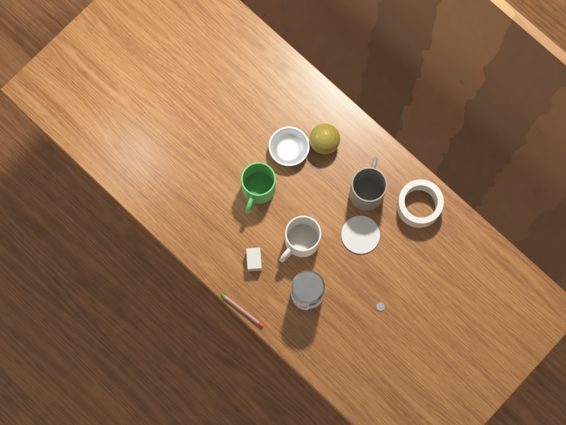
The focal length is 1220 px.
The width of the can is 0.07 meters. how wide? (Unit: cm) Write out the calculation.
Real span ≈ 7.0 cm (given)
Answer: 7.0 cm
